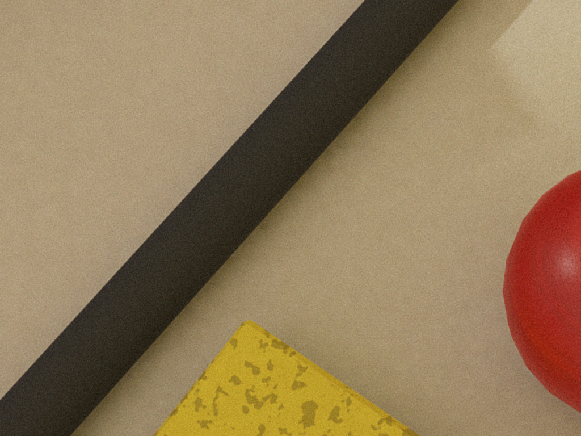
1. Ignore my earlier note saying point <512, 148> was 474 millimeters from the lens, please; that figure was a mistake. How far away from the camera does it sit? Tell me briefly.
Relative to the camera, point <512, 148> sits at a depth of 419 millimeters.
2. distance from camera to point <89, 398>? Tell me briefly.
Point <89, 398> has a depth from the camera of 399 millimeters.
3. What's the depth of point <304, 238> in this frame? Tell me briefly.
Measured from the camera, point <304, 238> is 424 millimeters away.
